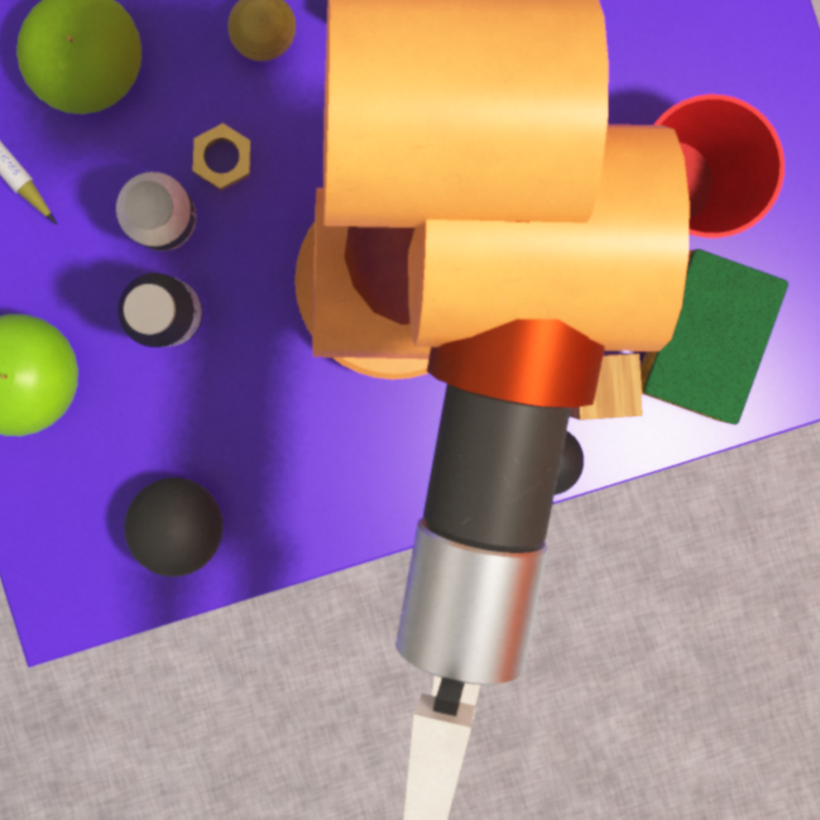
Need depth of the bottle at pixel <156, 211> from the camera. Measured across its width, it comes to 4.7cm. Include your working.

Actual span ≈ 4.7 cm, as given
Opposite edges: (131, 237), (181, 187)
Span in pixels = √((181 − 131)² + (237 − 187)²) = 71 px
Focal length ≈ 1550 px
Distance from the camera = focal length × actual span ÷ span in pixels = 1550 × 4.7 ÷ 71 = 102.6 cm
